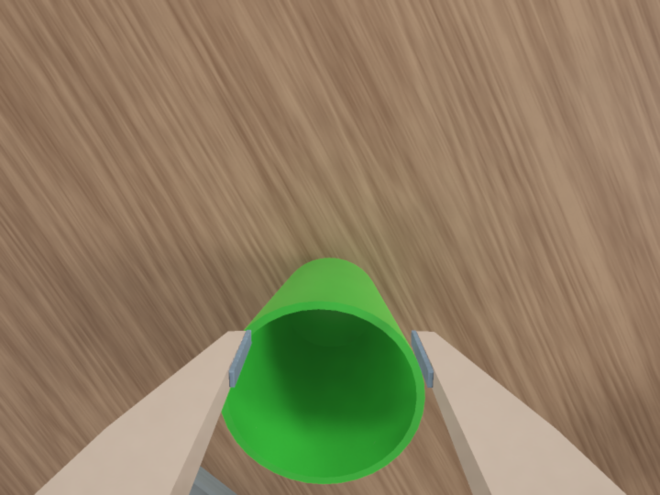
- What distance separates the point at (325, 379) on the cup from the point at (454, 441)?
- 13.6 cm.
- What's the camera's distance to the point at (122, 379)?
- 28.1 cm.
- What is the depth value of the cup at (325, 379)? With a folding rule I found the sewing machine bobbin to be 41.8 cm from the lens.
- 24.1 cm.
